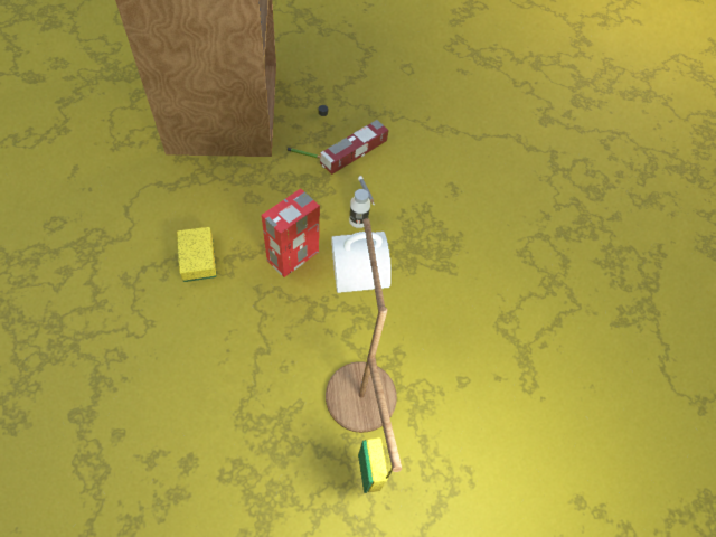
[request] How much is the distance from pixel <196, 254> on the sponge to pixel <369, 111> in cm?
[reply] About 61.1 cm
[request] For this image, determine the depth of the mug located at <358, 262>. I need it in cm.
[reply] About 83.9 cm
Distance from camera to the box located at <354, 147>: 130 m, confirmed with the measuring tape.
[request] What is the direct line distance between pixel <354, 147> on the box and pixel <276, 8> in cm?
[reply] About 62.4 cm
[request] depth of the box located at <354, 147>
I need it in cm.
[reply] Roughly 130.5 cm. The 130 m figure must have the wrong number or unit.
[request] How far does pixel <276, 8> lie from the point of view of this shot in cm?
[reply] About 162.4 cm
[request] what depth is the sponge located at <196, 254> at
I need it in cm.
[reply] About 112.1 cm
